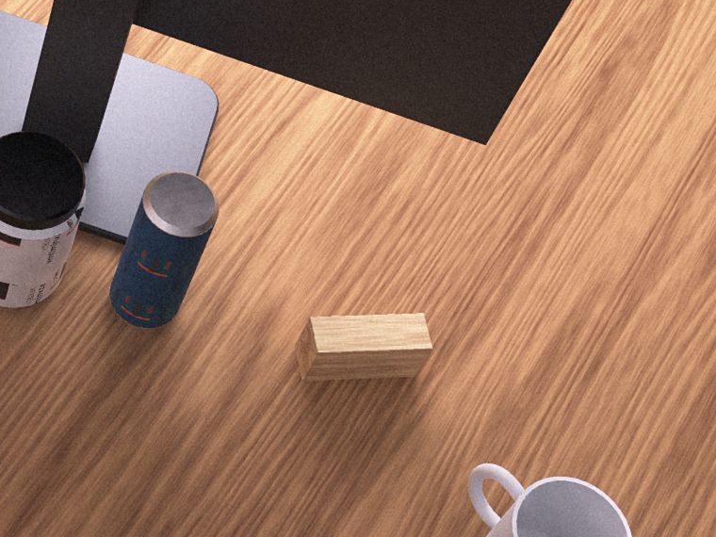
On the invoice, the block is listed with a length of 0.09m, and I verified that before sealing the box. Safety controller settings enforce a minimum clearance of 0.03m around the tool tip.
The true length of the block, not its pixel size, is 0.09m.
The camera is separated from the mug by 1.22m.
